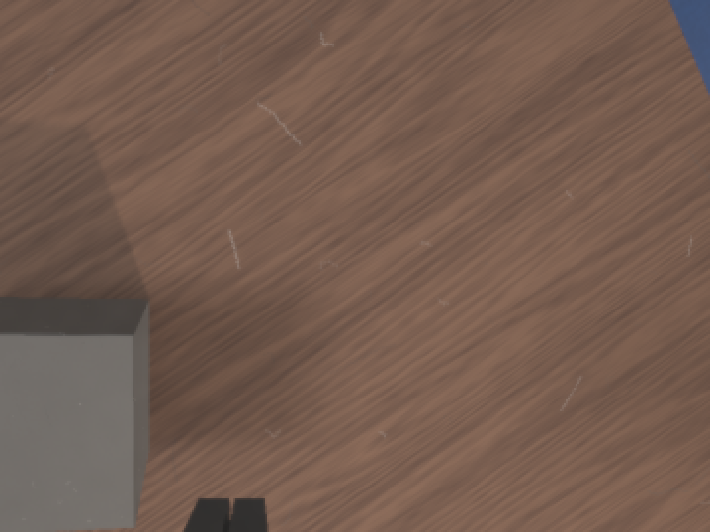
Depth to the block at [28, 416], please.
Approximately 137 millimetres
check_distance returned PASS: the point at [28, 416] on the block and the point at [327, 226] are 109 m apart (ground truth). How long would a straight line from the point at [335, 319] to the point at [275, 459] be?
Approximately 55 millimetres
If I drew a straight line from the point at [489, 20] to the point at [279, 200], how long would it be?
Approximately 92 millimetres
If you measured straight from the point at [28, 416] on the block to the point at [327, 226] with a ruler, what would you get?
It looks closer to 109 millimetres, so I'd double-check that 109 m.
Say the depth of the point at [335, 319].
Approximately 209 millimetres
